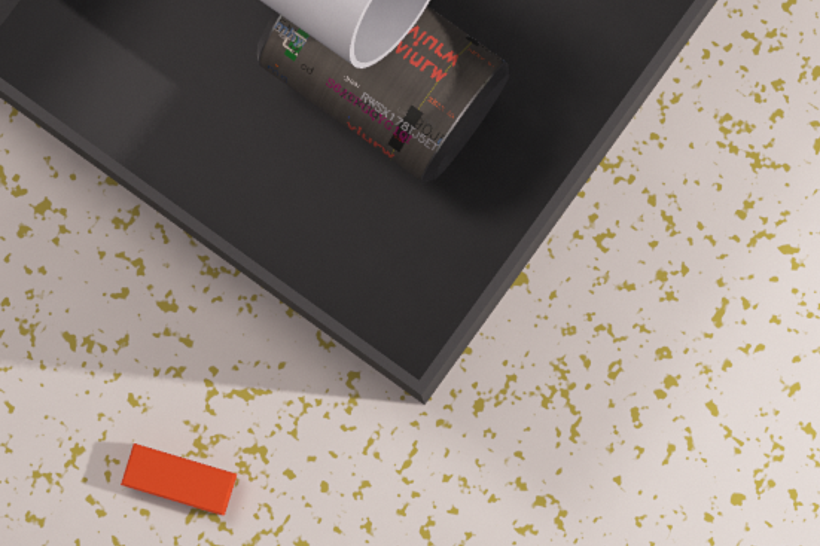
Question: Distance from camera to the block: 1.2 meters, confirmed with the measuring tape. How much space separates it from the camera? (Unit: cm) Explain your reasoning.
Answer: Depth = 120.0 cm, as given
There's nothing to calculate: the depth is 120.0 cm.
